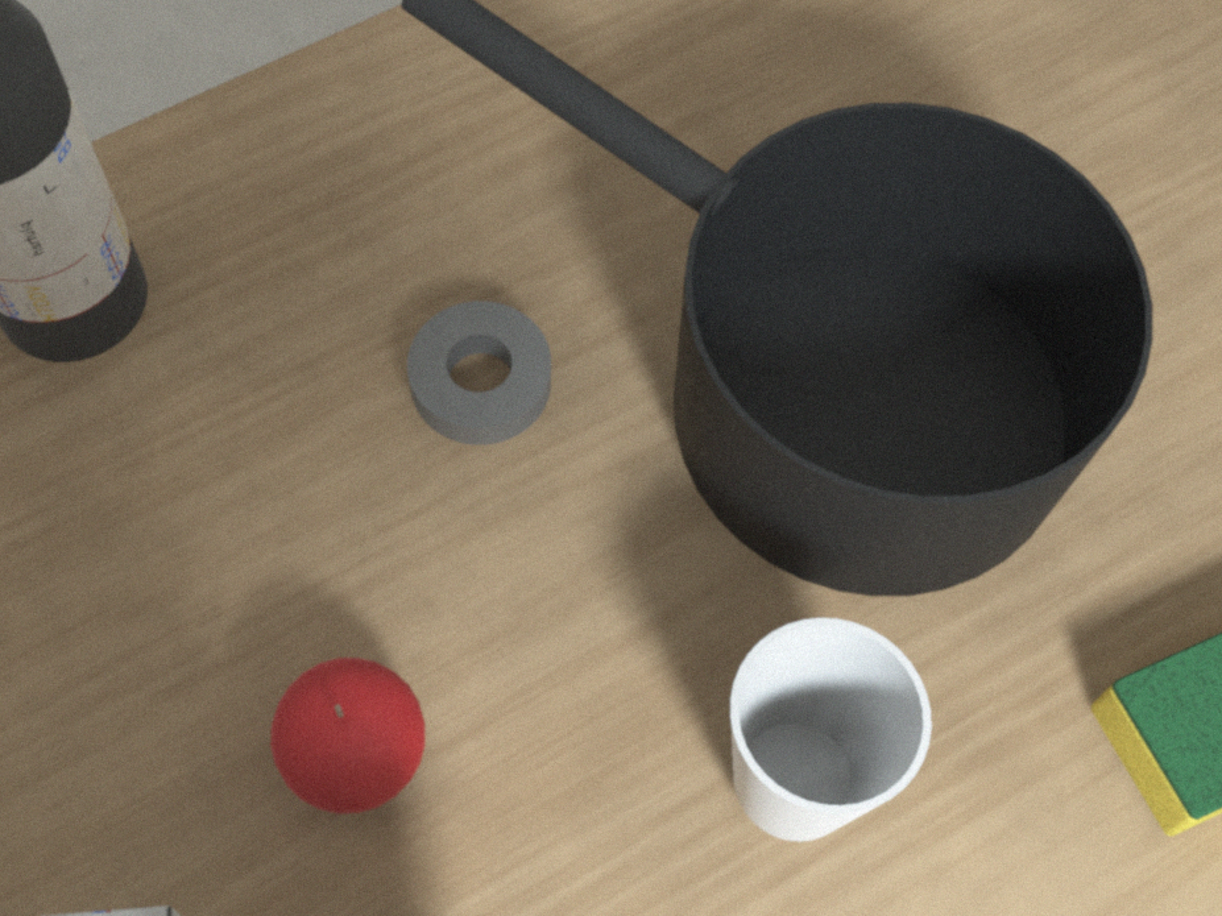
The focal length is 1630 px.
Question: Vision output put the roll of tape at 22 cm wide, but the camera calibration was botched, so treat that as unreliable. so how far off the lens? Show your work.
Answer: Physical size ≈ 6.9 cm
Edge pixels: (407, 373), (550, 373)
Apparent size = 550 − 407 = 143 px
Depth = focal length × physical size ÷ apparent size = 1630 × 6.9 ÷ 143 = 78.7 cm
